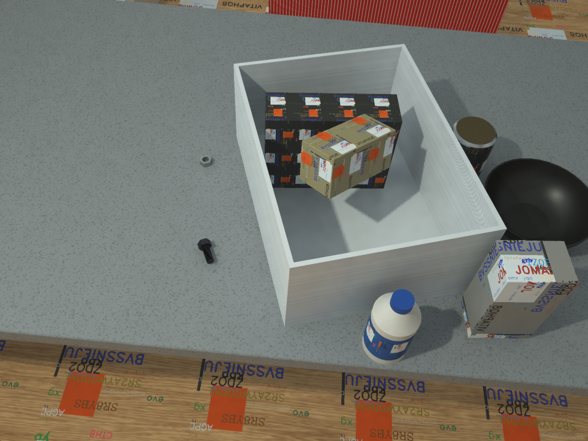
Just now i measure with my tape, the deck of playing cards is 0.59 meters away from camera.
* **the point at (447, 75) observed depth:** 1.21 meters
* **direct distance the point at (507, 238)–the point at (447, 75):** 0.42 meters
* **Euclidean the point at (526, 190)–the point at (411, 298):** 0.41 meters
